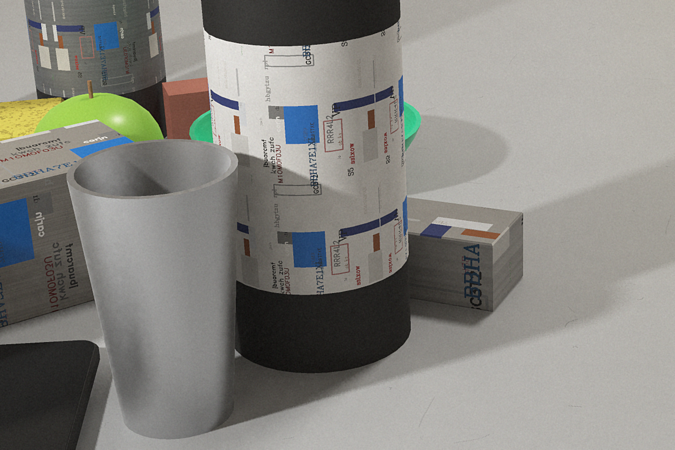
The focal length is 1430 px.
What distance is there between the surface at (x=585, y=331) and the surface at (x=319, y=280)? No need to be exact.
0.14 m
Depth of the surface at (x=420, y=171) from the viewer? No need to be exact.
I'd estimate 0.89 m.
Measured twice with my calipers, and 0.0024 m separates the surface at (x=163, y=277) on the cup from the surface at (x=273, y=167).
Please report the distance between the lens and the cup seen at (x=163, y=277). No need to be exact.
Roughly 0.57 m from the viewpoint.
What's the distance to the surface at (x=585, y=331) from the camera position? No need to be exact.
0.68 m or so.
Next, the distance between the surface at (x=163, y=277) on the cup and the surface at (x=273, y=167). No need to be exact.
I think there's been a mix-up: it looks like 0.08 m, not 0.0024 m.
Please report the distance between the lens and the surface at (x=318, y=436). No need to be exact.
It's about 0.61 m away.
